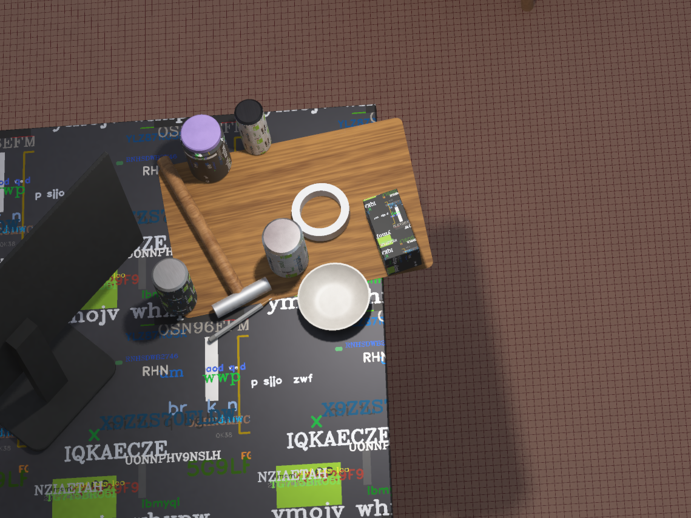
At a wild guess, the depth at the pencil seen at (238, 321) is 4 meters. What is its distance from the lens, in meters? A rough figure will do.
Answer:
The depth of the pencil seen at (238, 321) is 4.5 meters.
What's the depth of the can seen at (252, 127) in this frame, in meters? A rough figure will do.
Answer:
Relative to the camera, the can seen at (252, 127) sits at a depth of 4.6 meters.
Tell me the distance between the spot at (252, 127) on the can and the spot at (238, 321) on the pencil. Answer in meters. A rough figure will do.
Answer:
The Euclidean distance from the spot at (252, 127) on the can to the spot at (238, 321) on the pencil measures 0.4 meters.
